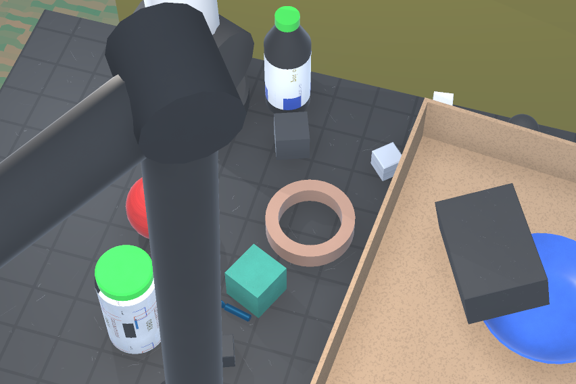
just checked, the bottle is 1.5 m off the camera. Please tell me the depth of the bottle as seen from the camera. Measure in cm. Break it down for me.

Depth = 150.0 cm (from the question)
Answer: 150.0 cm
